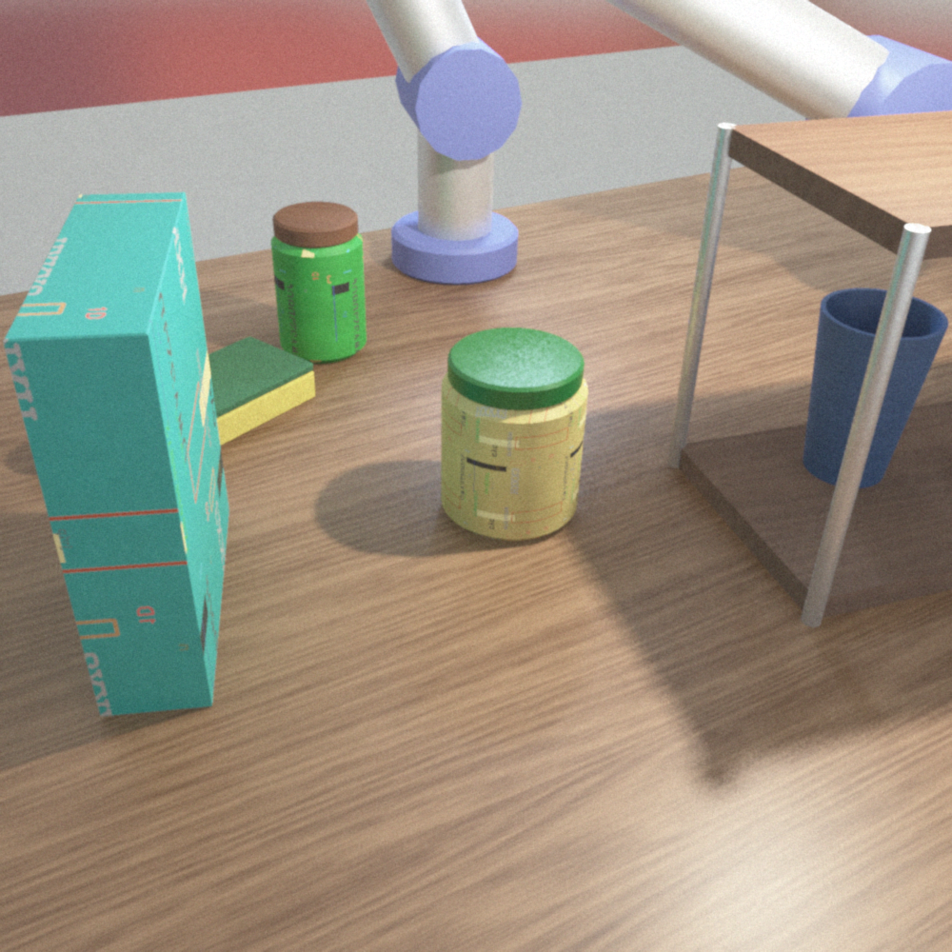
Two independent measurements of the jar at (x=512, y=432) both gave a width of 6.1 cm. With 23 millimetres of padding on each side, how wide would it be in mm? 107 millimetres
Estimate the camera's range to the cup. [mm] 448 millimetres
